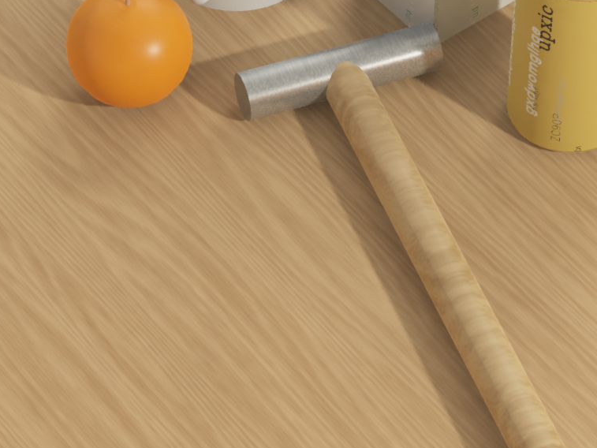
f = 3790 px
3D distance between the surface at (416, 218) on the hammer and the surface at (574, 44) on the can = 12 cm
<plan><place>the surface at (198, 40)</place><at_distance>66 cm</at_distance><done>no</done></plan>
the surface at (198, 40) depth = 207 cm
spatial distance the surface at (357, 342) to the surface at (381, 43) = 19 cm
